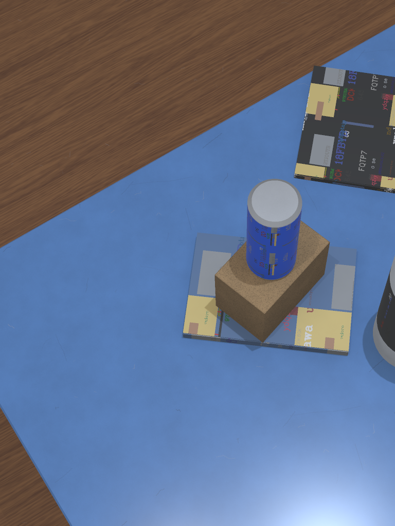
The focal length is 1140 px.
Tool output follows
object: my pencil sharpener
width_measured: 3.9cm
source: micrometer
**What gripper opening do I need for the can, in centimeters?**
5.1cm.

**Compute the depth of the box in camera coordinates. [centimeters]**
120.6cm.

